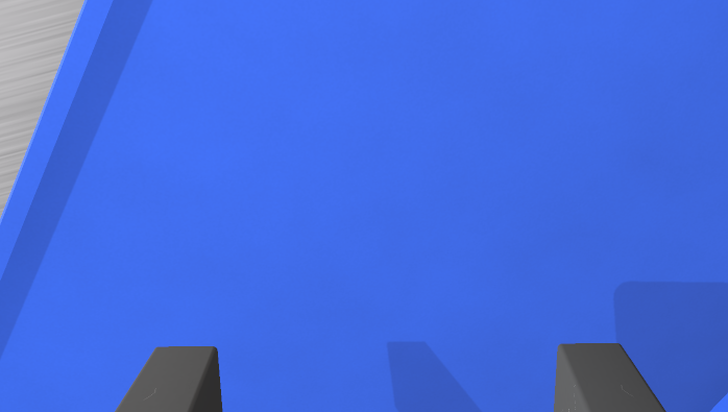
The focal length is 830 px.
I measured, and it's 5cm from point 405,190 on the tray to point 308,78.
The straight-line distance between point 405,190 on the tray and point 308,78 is 5cm.
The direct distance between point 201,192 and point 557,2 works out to 11.6cm.
